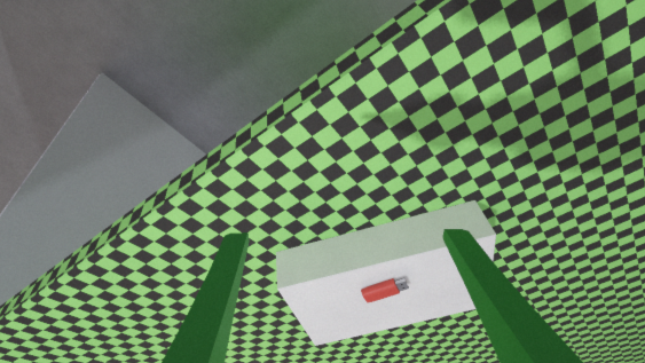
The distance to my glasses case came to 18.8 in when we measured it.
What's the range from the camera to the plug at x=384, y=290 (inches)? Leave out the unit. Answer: 12.4
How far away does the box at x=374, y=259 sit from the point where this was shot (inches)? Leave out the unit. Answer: 12.1
